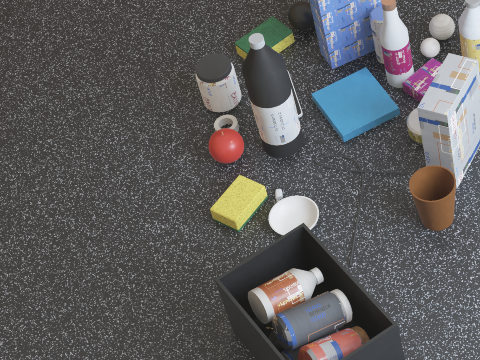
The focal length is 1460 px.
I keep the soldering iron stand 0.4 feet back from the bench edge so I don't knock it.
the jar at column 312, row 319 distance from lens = 8.6 feet.
